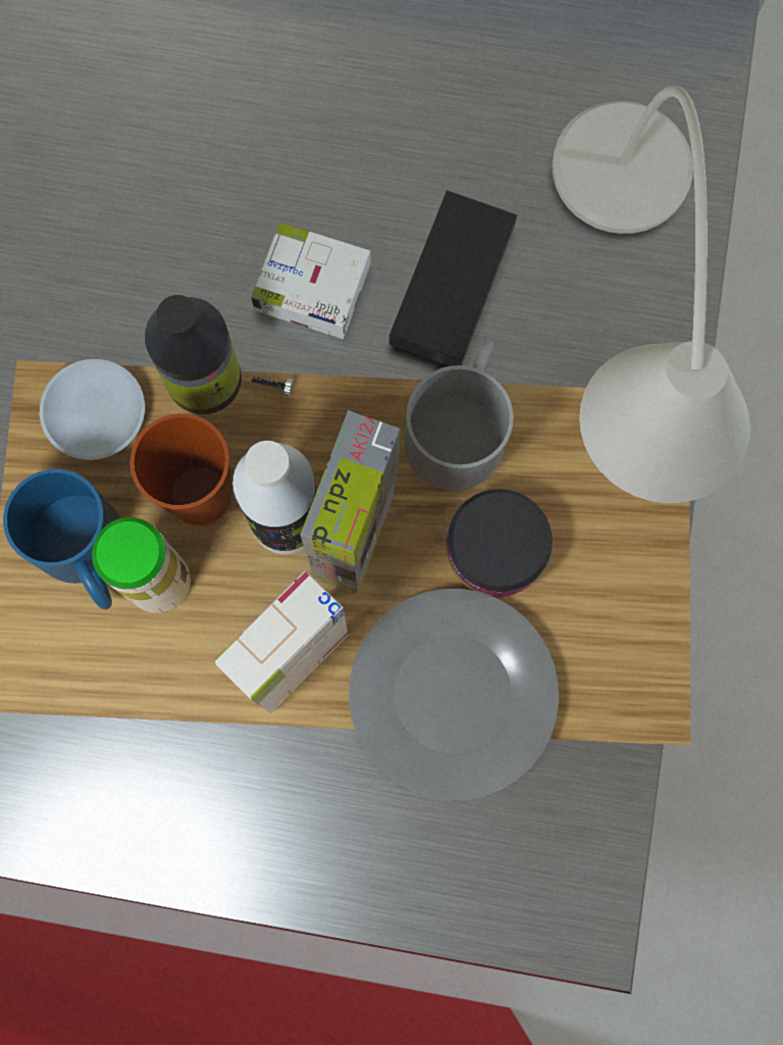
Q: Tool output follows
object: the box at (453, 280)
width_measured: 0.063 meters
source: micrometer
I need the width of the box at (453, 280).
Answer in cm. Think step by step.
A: Physical span: about 6.3 cm (your figure)
So the width is 6.3 cm.
